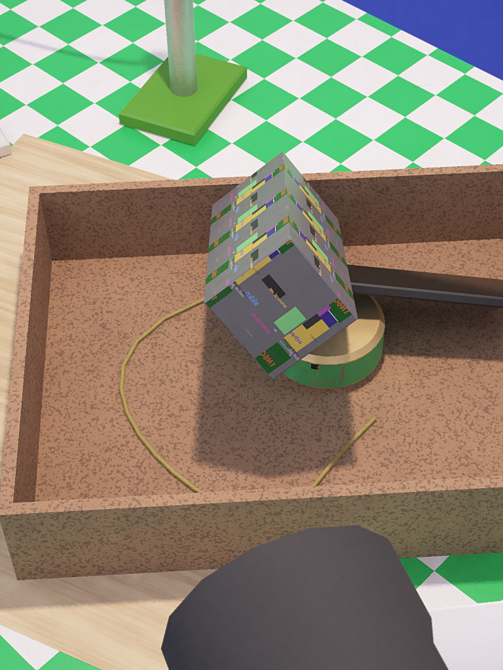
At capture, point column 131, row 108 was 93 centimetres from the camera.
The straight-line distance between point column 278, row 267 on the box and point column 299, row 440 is 13.3 centimetres.
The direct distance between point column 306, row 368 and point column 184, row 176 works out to 22.1 centimetres.
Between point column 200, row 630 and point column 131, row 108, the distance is 65.9 centimetres.
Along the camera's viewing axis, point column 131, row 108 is 93 centimetres out.
